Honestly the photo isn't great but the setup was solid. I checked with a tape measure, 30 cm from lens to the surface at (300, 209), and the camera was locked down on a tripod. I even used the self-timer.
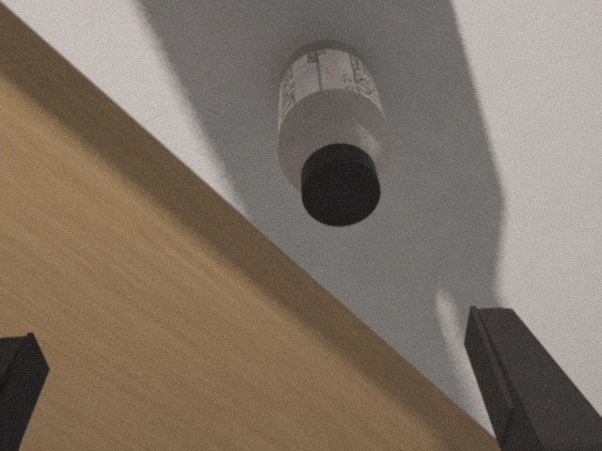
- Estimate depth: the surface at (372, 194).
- That's 19 cm.
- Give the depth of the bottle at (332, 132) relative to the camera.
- 19 cm from the camera.
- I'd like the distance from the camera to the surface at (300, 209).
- 30 cm from the camera.
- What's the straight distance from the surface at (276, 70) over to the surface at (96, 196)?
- 85 cm
